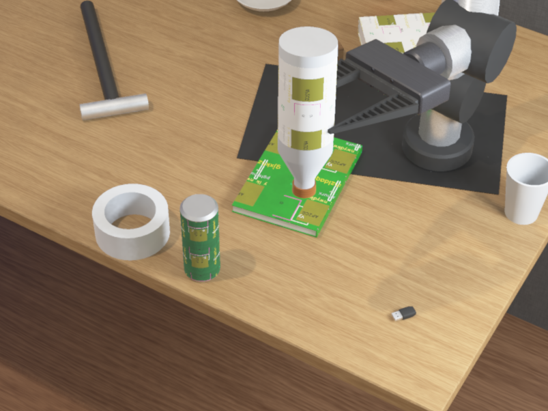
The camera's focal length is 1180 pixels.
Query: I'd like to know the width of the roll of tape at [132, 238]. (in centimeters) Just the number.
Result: 11
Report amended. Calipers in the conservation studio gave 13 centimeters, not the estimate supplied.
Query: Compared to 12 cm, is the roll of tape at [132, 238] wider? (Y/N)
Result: Y
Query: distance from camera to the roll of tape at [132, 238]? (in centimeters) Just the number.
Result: 206
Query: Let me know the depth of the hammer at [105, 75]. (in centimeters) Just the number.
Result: 240
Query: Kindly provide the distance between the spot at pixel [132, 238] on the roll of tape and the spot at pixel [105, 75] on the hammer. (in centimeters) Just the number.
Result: 48
